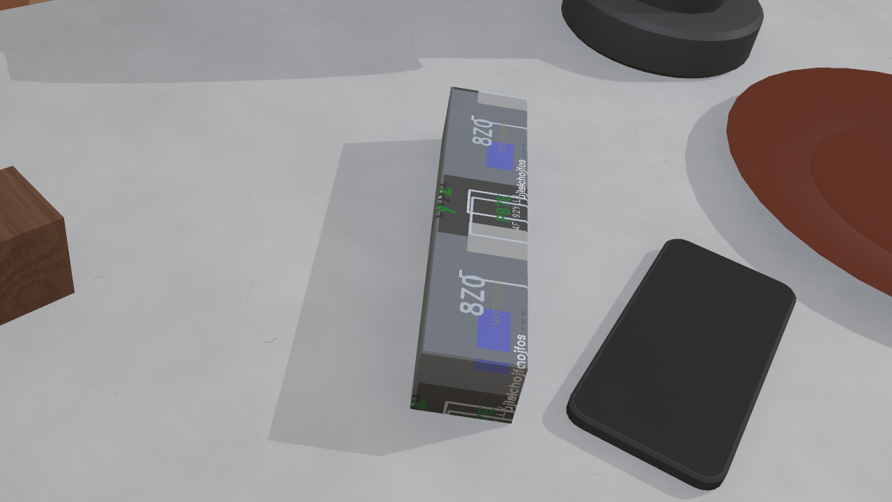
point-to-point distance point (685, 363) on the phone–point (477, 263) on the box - 10.5 cm
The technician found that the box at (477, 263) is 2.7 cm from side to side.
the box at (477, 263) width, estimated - 2.7 cm
